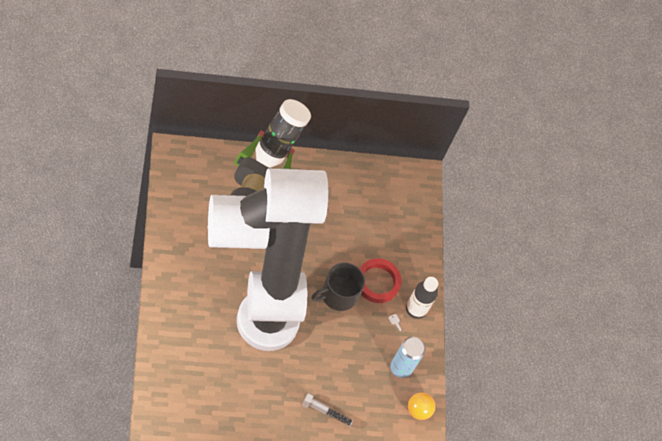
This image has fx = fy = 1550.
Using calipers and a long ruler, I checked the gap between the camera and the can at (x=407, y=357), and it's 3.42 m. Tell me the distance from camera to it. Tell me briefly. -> Depth: 3.42 m.
